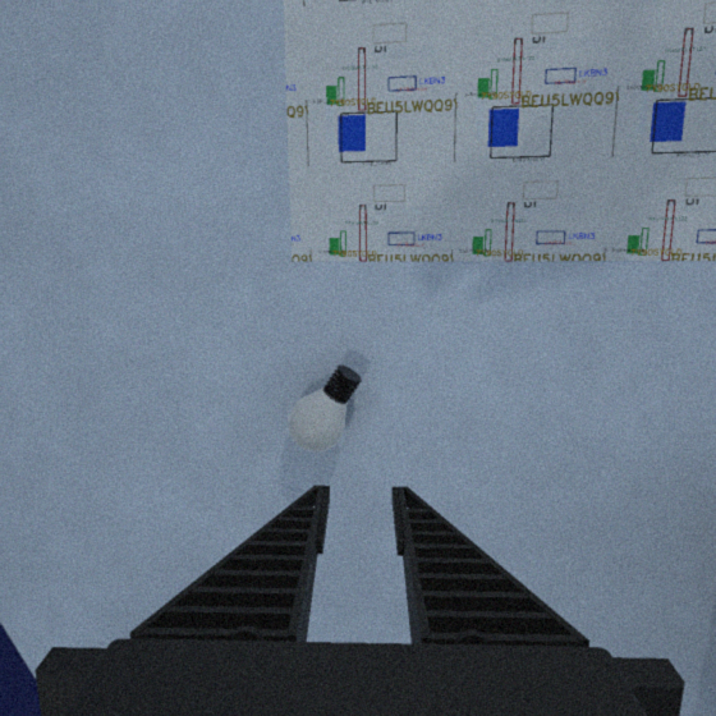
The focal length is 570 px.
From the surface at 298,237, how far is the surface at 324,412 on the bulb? 3.4 in
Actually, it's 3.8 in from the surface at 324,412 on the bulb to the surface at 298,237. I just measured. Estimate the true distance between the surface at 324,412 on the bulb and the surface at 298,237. 3.8 in
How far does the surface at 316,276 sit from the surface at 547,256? 4.8 in
